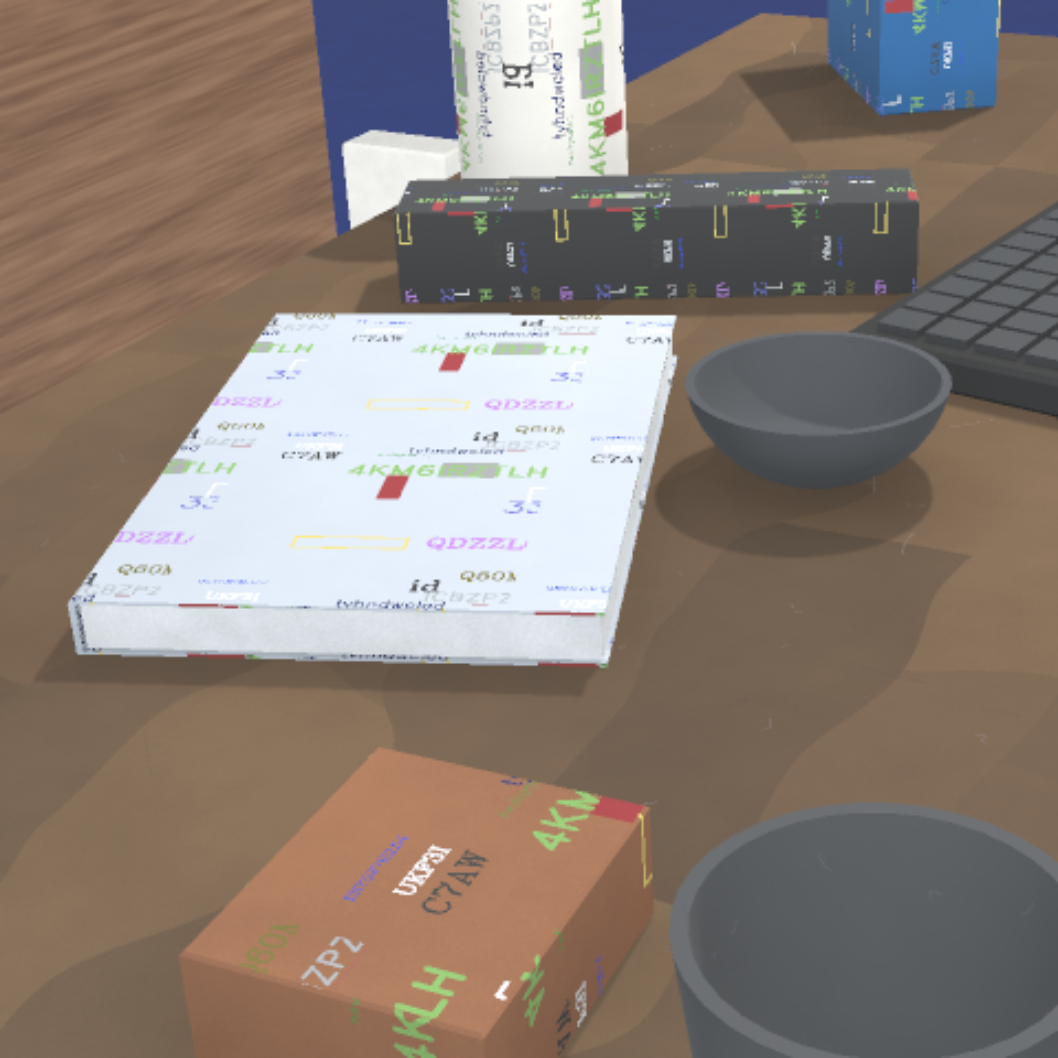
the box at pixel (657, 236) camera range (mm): 783
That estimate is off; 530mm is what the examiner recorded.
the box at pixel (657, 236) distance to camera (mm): 530
